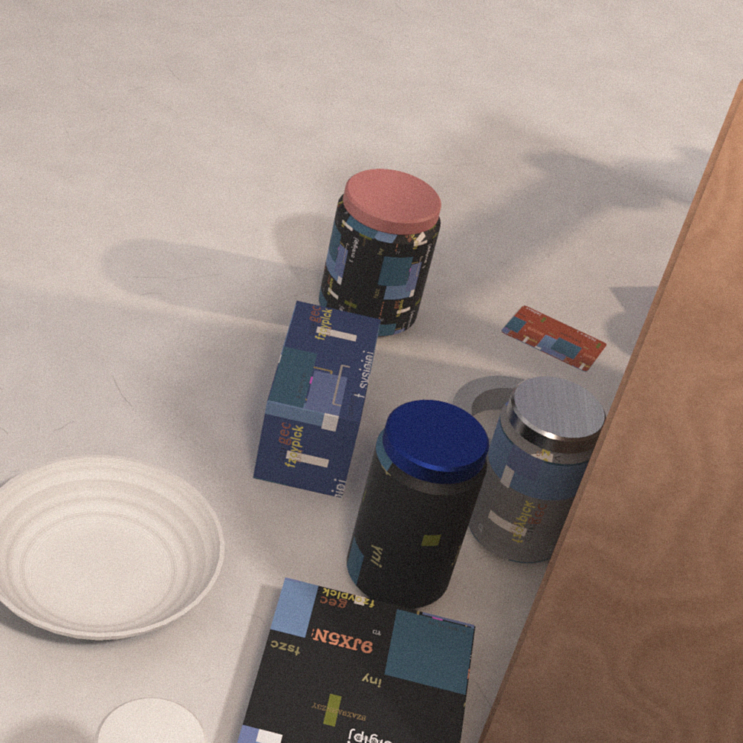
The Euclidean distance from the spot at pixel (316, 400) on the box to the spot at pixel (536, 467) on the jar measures 16.5 cm.
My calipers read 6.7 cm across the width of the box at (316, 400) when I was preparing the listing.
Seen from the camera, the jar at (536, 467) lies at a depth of 91.5 cm.
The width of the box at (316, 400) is 6.7 cm.
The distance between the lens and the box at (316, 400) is 95.8 cm.
